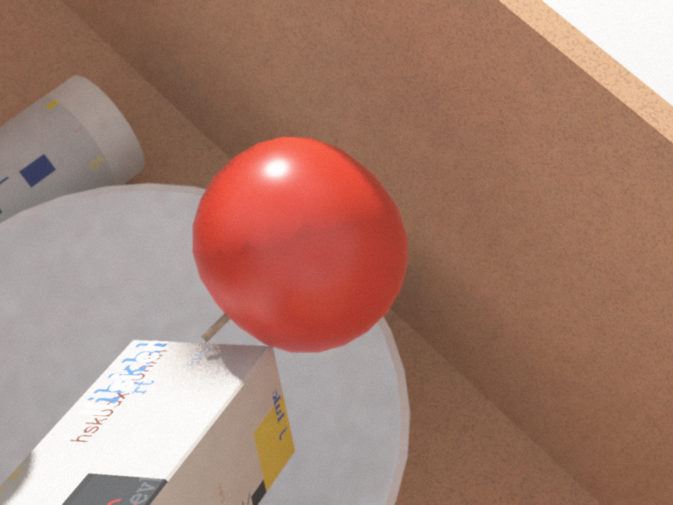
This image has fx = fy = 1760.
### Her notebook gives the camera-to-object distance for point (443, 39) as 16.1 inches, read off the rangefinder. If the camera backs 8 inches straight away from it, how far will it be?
24.1 inches.

